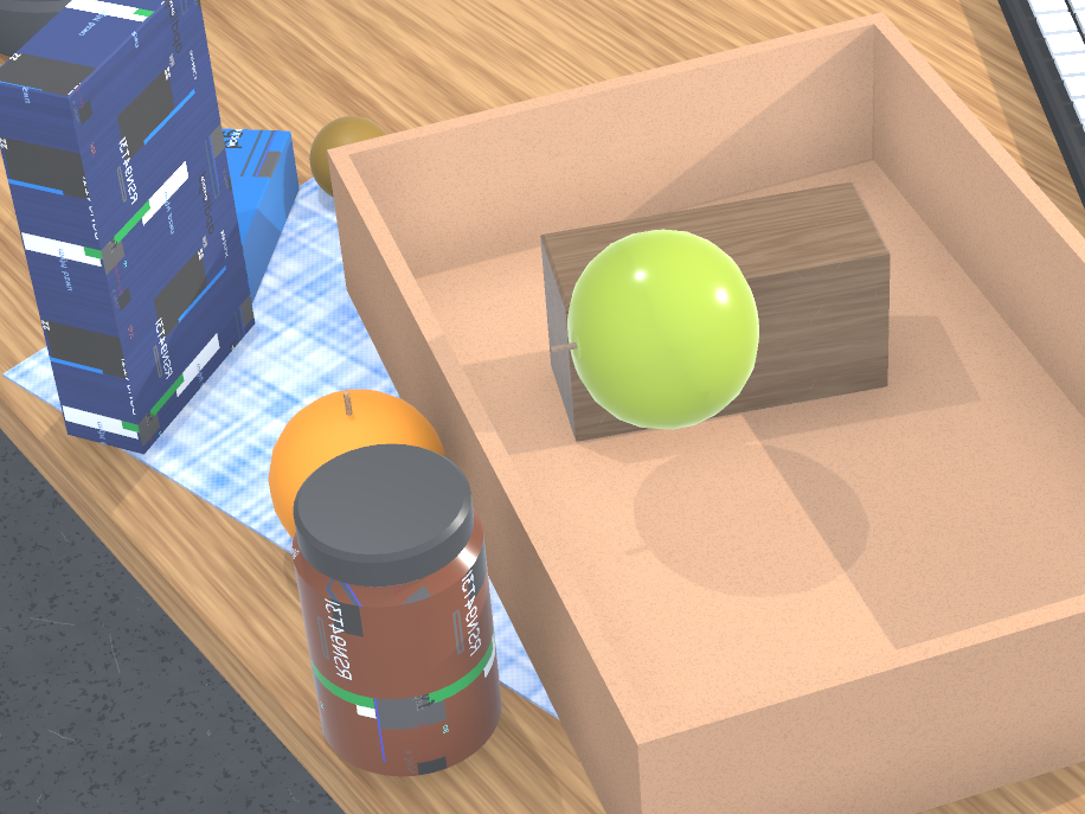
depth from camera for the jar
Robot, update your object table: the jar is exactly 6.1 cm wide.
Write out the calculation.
Real span: about 6.1 cm, as given
Endpoints: (305, 625), (489, 594)
Span in pixels = sqrt((489 - 305)^2 + (625 - 594)^2) = 187 px
Focal length: about 2690 px
Distance = focal length * real span / span in pixels = 2690 * 6.1 / 187 = 87.7 cm
